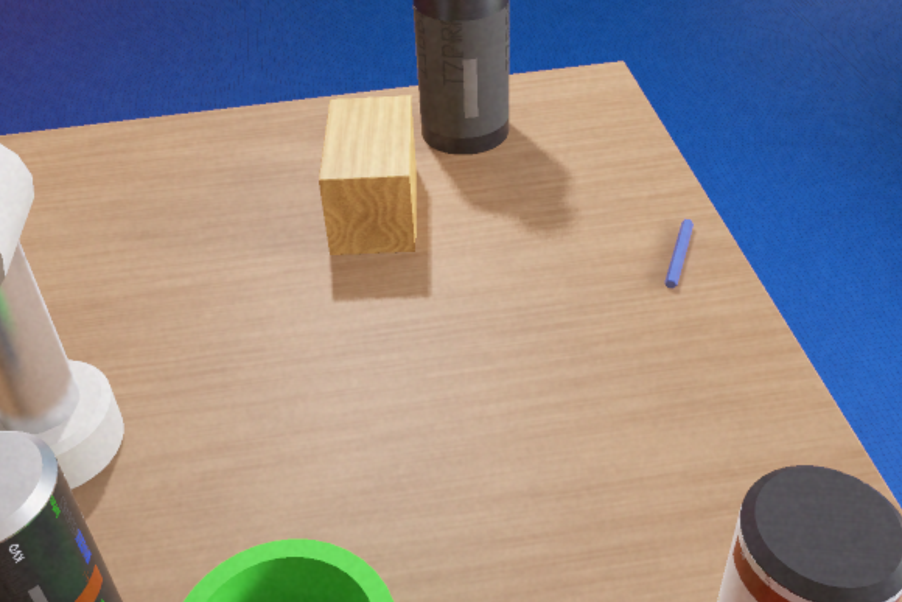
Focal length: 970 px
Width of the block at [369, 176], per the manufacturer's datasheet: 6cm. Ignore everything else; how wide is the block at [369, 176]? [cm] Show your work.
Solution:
Physical size ≈ 6.0 cm (given)
There's nothing to calculate: the width is 6.0 cm.
